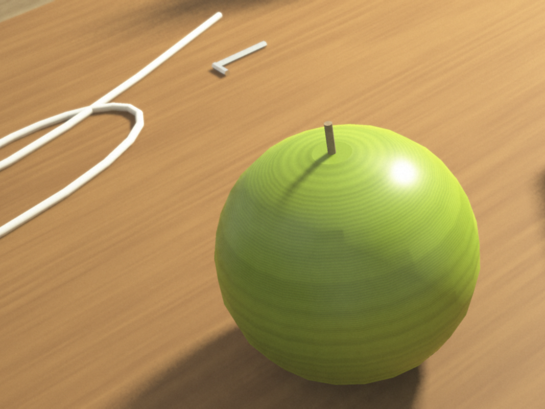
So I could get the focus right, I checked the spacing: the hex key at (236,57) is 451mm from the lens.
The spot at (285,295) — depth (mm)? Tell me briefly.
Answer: The spot at (285,295) sits 231mm from the camera.
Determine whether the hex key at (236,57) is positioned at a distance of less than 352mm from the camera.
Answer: No
